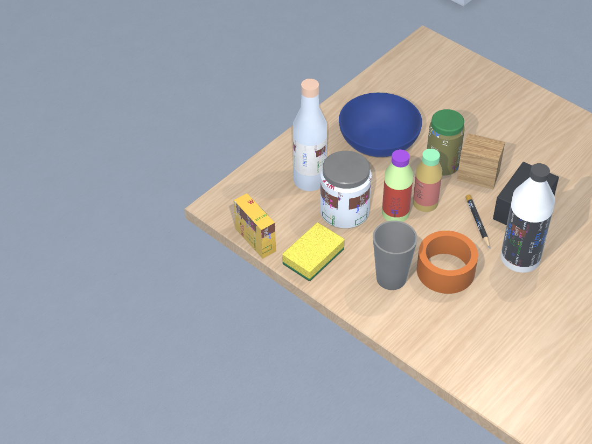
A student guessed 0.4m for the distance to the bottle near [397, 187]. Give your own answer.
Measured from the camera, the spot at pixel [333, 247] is 1.9m away.
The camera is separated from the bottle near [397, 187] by 1.9m.
